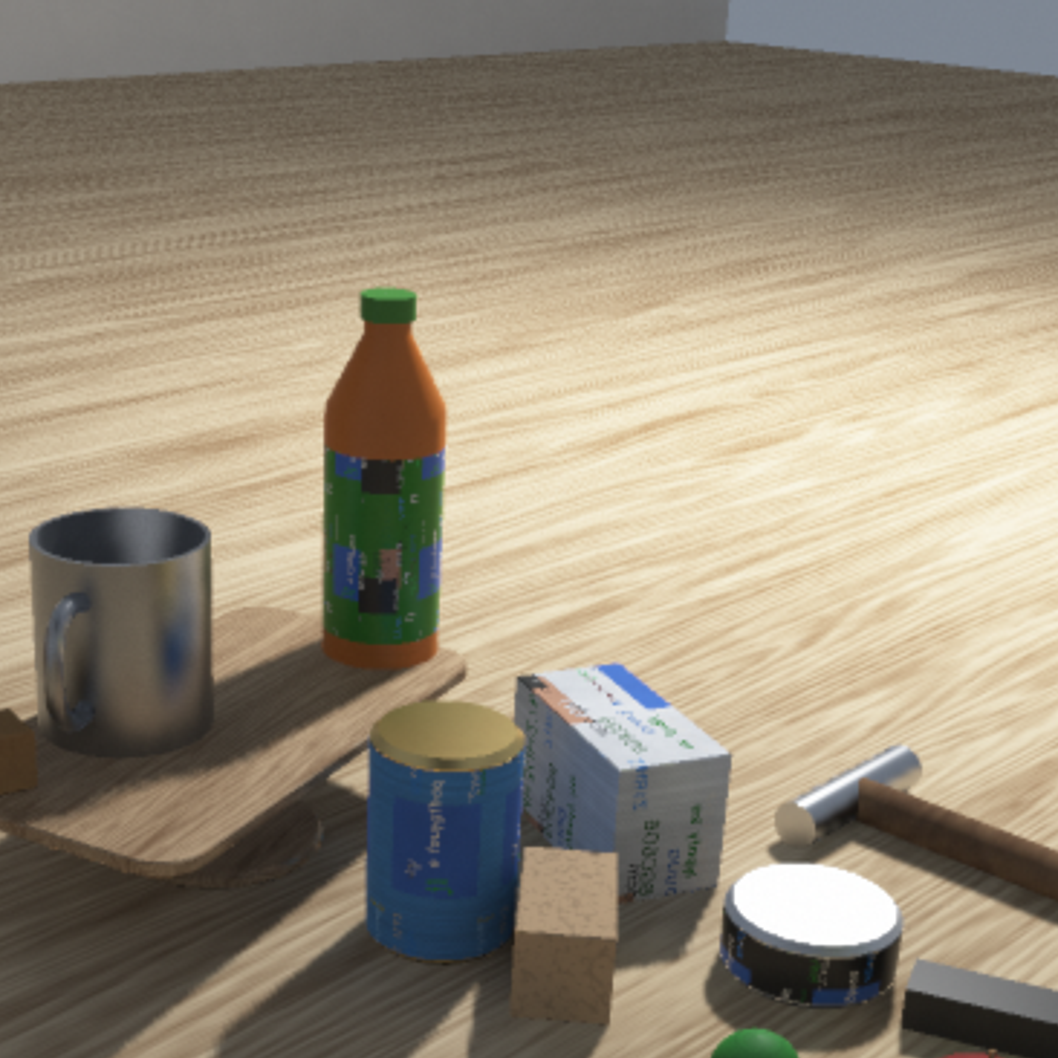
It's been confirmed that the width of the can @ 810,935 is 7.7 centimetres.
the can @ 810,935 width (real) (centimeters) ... 7.7
